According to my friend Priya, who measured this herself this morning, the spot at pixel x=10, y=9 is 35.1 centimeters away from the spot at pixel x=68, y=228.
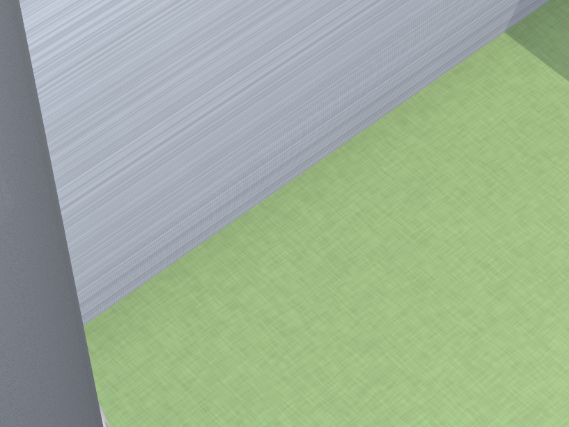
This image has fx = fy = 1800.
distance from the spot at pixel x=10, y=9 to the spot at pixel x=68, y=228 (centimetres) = 35.1
